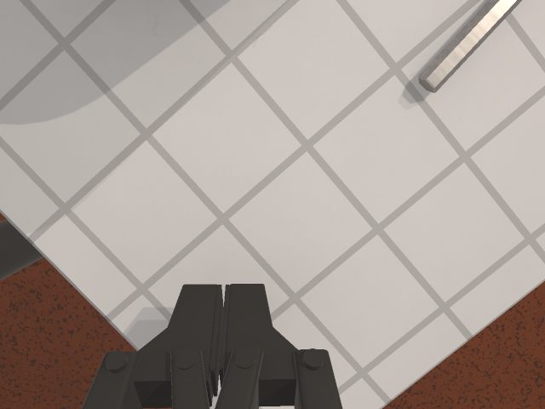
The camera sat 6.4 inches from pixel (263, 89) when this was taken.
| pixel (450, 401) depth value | 49.1 inches |
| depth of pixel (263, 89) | 6.4 inches |
